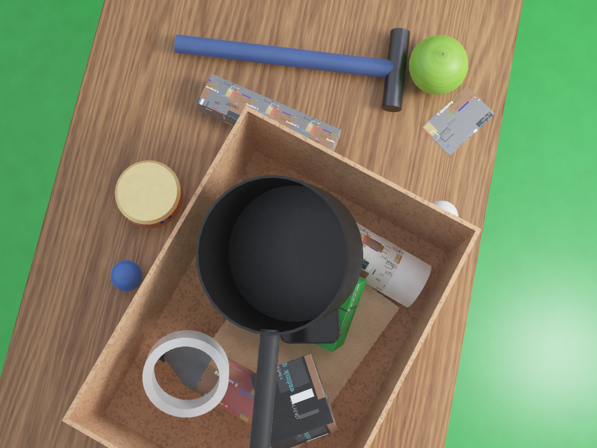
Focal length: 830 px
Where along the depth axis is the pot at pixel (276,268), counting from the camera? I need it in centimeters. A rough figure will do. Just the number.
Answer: 98
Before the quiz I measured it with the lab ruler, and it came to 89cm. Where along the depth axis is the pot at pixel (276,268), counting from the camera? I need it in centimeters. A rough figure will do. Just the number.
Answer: 89
